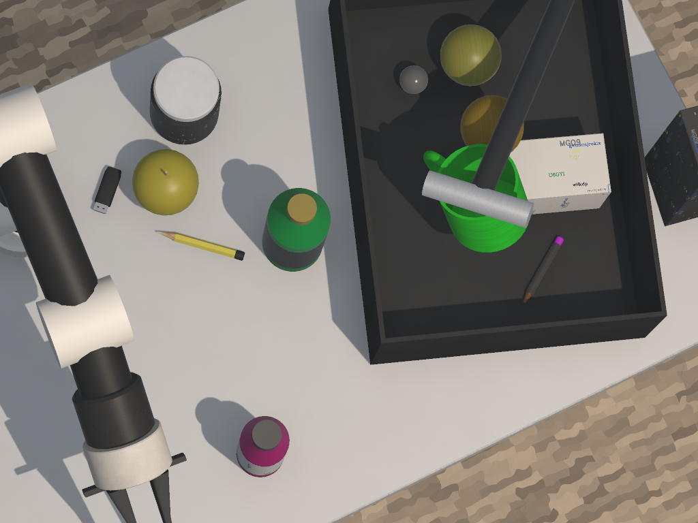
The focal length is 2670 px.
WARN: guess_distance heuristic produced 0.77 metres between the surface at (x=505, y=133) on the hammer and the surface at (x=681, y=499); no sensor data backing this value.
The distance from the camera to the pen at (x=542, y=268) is 2.88 metres.
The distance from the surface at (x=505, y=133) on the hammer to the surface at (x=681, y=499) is 1.06 metres.
